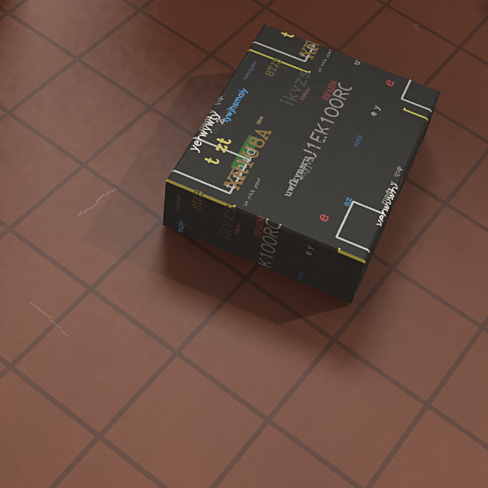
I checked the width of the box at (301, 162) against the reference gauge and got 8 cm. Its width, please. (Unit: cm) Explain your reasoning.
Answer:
Actual size = 8.0 cm (given)
So the width is 8.0 cm.
